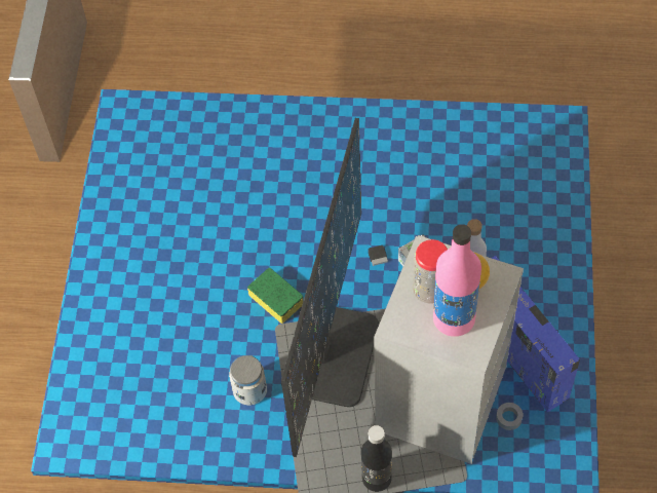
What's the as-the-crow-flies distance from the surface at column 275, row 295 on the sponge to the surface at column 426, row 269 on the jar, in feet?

2.1

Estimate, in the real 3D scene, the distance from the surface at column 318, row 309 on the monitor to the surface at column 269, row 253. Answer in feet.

1.6

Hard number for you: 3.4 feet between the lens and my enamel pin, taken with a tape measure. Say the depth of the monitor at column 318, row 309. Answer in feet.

8.7

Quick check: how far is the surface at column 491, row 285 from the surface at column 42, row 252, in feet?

6.2

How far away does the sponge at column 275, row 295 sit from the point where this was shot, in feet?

9.9

